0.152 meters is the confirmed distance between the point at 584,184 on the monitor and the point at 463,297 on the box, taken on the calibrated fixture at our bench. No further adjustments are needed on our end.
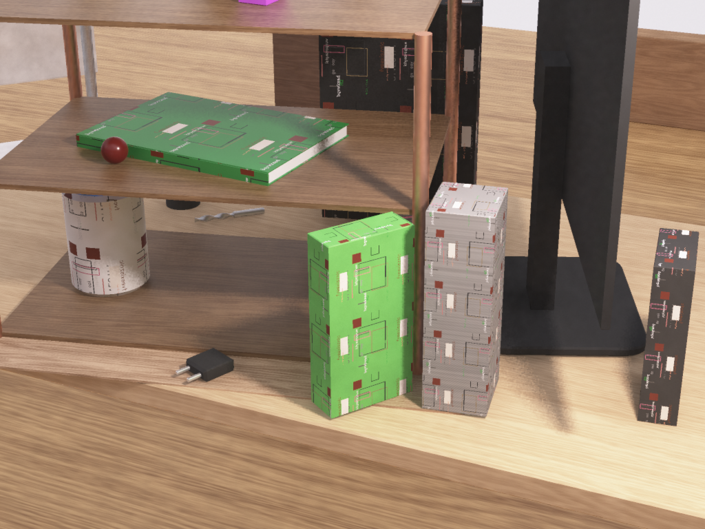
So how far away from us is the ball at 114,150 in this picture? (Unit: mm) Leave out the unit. 1290
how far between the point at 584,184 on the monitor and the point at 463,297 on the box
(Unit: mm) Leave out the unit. 152
